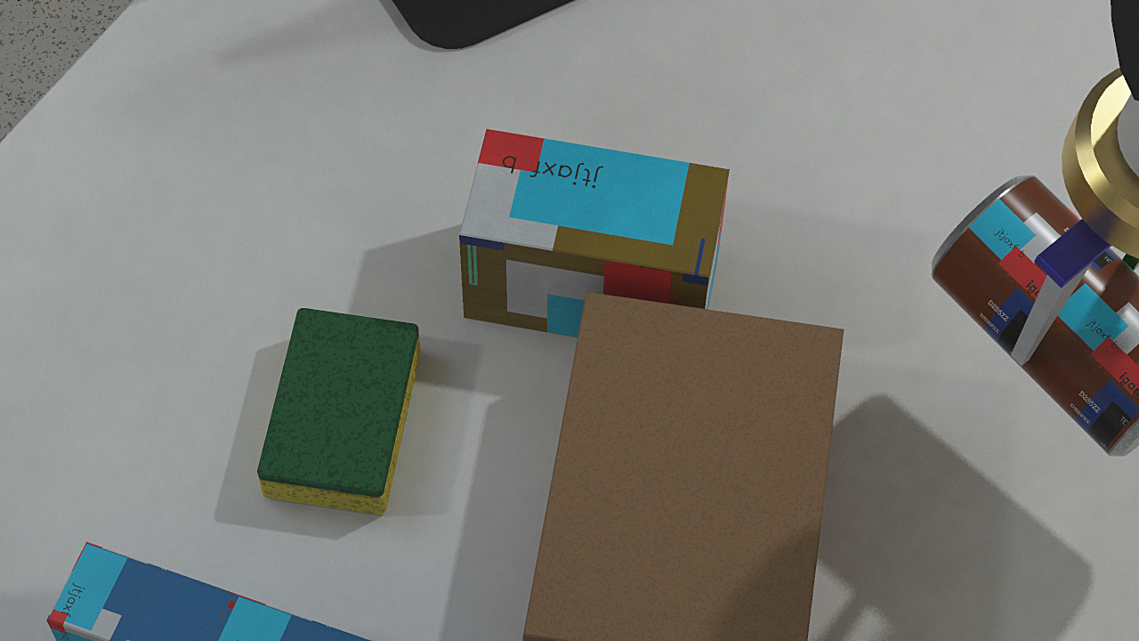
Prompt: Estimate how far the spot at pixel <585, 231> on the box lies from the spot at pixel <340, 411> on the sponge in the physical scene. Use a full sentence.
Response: The direct distance between the spot at pixel <340, 411> on the sponge and the spot at pixel <585, 231> on the box works out to 5.8 in.

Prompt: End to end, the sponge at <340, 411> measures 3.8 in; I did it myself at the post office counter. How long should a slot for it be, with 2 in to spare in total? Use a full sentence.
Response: Going by the figure you gave, it's 5.8 in.

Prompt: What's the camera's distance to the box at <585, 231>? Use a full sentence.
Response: The box at <585, 231> is at a depth of 43.1 in.

